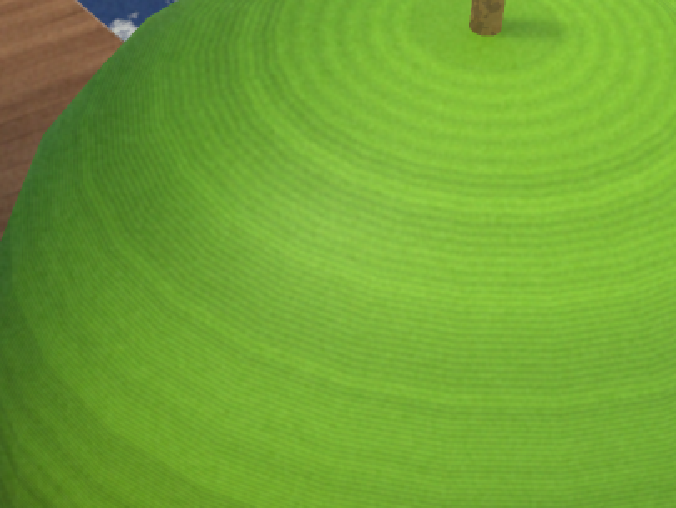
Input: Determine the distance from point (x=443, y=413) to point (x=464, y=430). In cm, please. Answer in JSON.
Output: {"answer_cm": 0.2}
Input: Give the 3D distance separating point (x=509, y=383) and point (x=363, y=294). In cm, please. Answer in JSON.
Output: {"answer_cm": 1.3}
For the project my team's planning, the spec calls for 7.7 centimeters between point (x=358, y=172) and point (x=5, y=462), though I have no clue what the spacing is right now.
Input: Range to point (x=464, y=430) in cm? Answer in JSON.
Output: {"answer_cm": 42.7}
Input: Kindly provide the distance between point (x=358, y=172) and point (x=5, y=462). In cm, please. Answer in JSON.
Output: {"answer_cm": 4}
